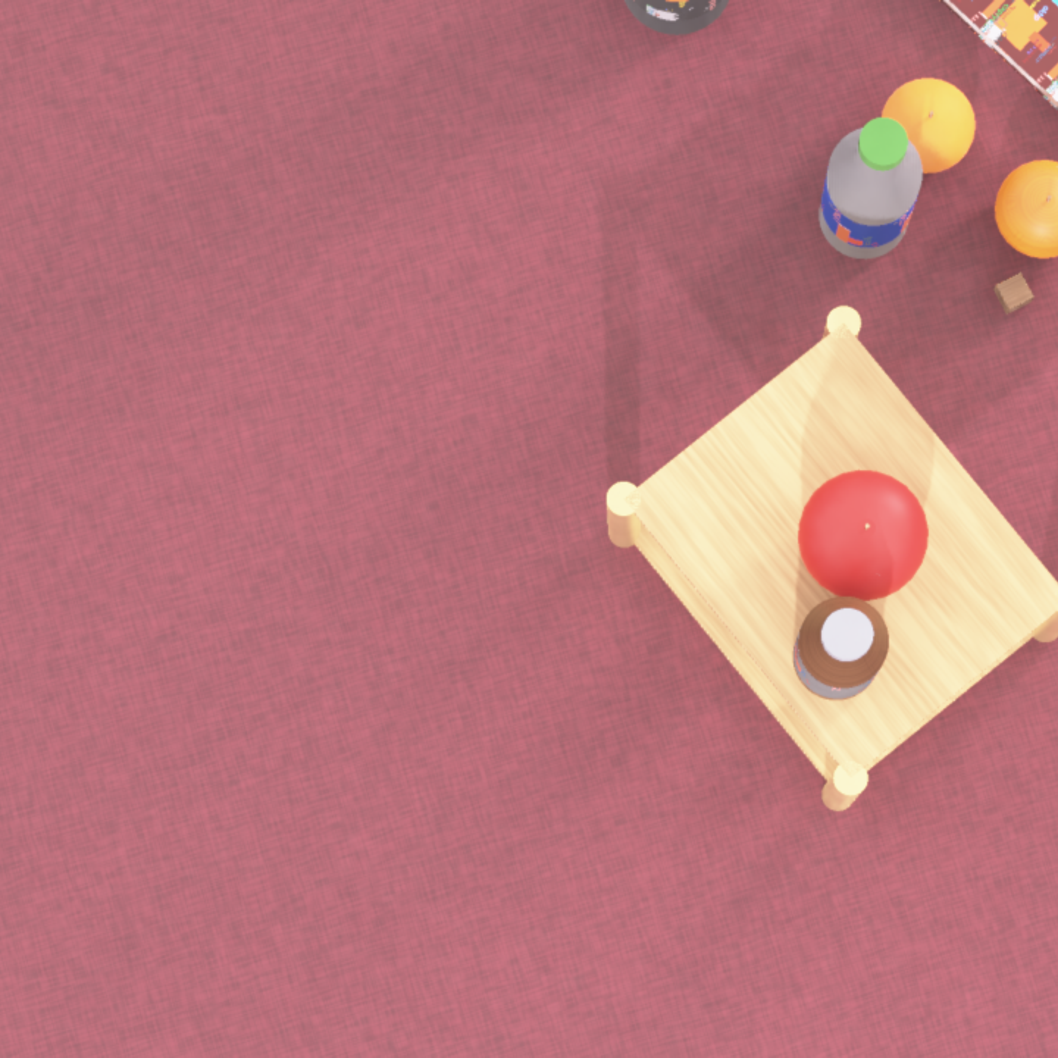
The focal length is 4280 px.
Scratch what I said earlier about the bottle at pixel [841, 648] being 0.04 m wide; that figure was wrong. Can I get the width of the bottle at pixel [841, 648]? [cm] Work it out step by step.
Depth ~ 253.3 cm
Edge pixels: (801, 628), (880, 668)
Apparent size = sqrt((880 - 801)**2 + (668 - 628)**2) = 89 px
Real size = depth * apparent size / focal length = 253.3 * 89 / 4280 = 5.3 cm
